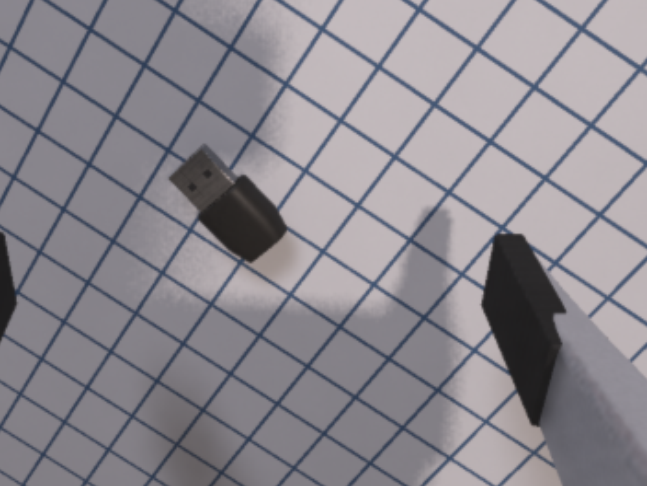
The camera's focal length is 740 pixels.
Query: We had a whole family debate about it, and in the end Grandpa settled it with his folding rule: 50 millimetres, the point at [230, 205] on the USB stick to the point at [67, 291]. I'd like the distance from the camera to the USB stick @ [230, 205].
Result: About 147 millimetres.
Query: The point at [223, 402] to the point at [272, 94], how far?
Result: About 75 millimetres.
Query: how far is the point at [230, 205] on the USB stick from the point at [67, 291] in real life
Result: 50 millimetres.
